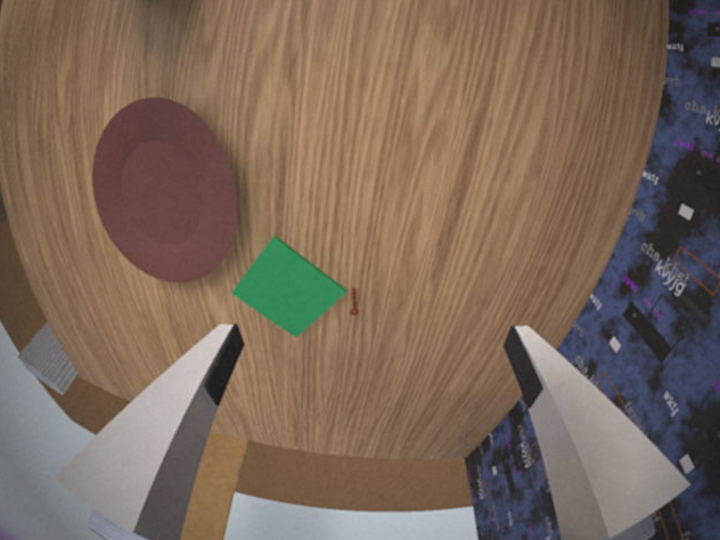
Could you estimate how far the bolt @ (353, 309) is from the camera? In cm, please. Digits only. 31.1
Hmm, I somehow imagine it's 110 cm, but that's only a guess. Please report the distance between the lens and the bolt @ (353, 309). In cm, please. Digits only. 31.1
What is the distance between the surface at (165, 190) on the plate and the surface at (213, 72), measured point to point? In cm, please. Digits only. 12.7
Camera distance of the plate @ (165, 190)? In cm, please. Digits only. 24.8
